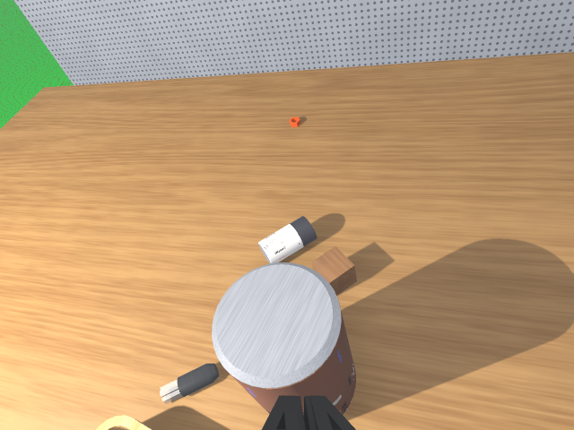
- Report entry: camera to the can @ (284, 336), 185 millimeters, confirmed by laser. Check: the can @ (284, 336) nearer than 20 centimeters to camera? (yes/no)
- yes
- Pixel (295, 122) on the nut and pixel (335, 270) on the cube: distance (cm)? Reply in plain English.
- I get 21.7 centimeters.
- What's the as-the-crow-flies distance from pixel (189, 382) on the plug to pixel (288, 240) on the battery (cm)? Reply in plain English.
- It comes to 12.8 centimeters.
